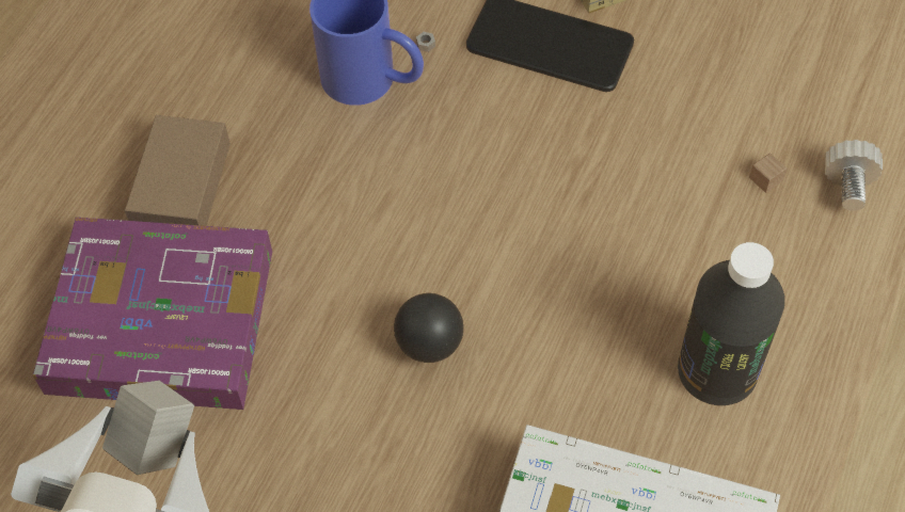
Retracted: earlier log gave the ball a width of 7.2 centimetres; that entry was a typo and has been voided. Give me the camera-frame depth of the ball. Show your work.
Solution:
Actual size ≈ 5.5 cm
Edge pixels: (394, 328), (462, 328)
Size in the image = 462 − 394 = 68 px
Focal length ≈ 1430 px
Distance from the camera = focal length × actual size ÷ size in the image = 1430 × 5.5 ÷ 68 = 115.7 cm
